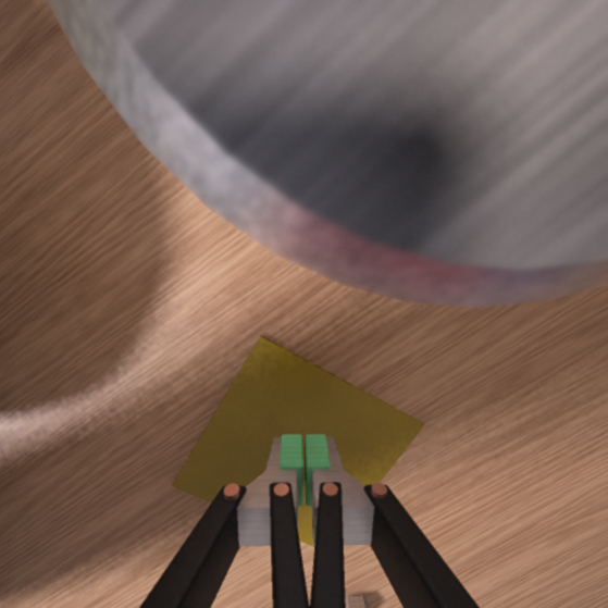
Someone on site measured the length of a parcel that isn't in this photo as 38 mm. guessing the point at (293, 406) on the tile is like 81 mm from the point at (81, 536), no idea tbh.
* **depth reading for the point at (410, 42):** 19 mm.
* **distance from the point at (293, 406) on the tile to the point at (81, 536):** 141 mm.
